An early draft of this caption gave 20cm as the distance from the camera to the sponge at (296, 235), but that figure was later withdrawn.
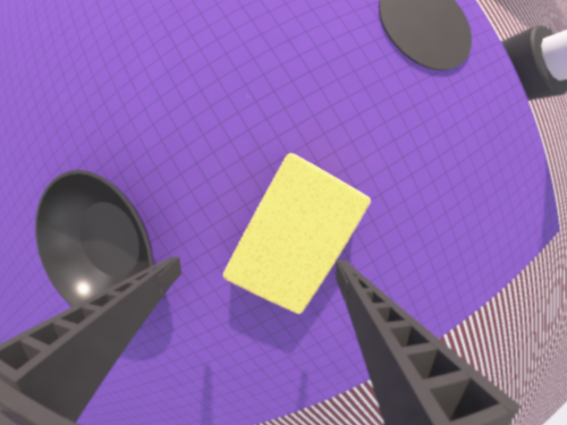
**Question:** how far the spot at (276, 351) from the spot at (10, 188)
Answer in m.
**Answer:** 0.36

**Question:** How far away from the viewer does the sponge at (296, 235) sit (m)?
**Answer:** 0.185

